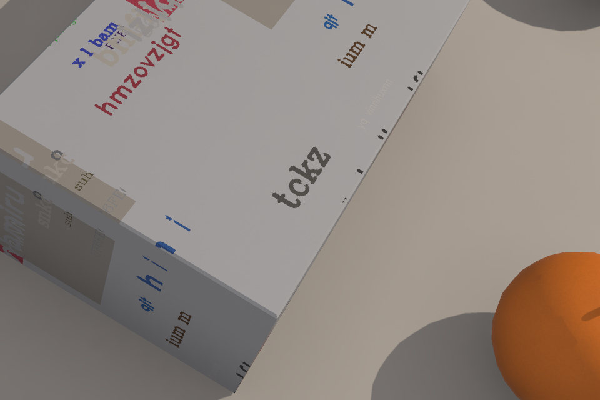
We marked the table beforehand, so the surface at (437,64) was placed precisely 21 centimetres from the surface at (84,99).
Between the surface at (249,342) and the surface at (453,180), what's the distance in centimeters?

15.8 centimetres.

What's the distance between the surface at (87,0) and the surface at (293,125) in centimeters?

14.8 centimetres.

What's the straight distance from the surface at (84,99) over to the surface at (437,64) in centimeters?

21 centimetres.

